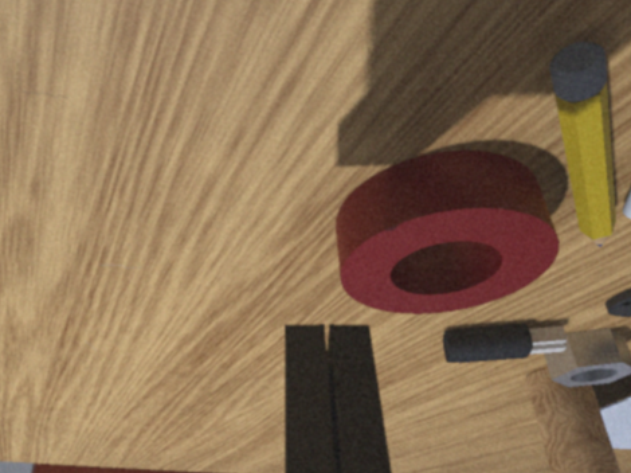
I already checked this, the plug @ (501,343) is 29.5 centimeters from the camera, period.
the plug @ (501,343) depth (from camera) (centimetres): 29.5
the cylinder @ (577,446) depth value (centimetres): 34.2
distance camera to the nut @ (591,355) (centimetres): 31.1
